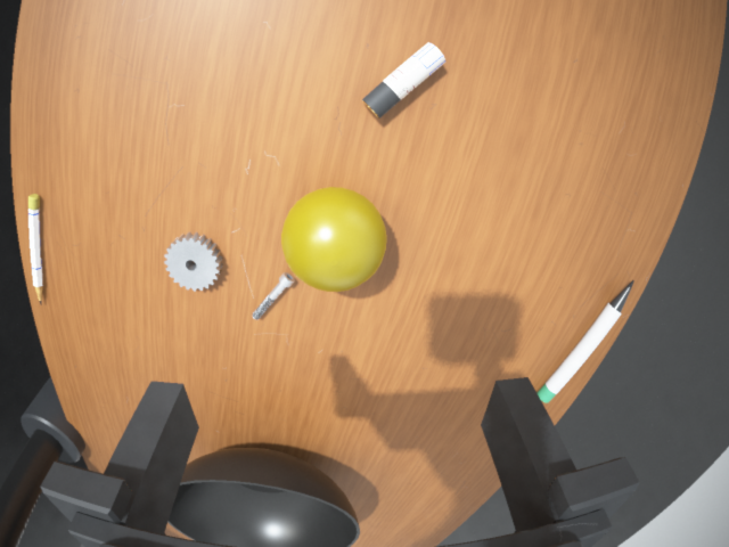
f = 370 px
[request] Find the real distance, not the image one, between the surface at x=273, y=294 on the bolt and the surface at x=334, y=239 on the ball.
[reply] about 3.3 inches
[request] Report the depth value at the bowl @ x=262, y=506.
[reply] about 14.3 inches
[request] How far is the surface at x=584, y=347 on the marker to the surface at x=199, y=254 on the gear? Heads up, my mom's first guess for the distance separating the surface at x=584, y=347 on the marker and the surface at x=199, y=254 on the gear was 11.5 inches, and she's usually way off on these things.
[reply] about 12.2 inches
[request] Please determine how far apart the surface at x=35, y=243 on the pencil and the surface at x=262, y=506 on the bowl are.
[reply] about 14.2 inches
